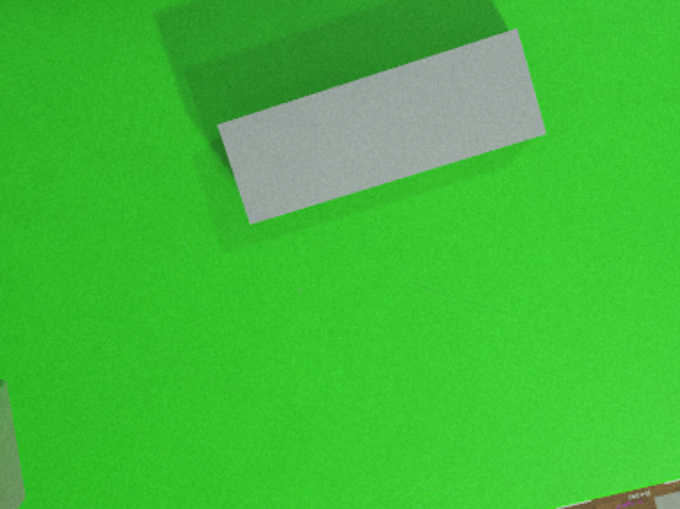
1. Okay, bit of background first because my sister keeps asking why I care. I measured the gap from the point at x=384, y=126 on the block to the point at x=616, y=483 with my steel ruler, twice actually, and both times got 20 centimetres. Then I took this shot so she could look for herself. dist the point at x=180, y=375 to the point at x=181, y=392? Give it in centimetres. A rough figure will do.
1
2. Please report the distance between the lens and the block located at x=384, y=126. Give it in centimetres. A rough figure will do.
38
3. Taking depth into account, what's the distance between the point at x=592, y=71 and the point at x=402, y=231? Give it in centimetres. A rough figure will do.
11
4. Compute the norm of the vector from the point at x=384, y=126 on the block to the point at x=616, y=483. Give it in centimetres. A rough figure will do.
20
